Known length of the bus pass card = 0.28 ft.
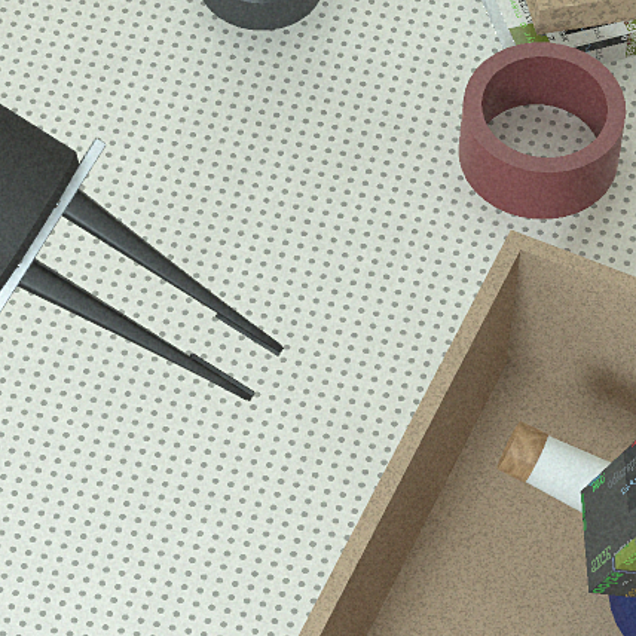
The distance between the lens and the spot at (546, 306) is 8.1 ft.
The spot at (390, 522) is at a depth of 7.7 ft.
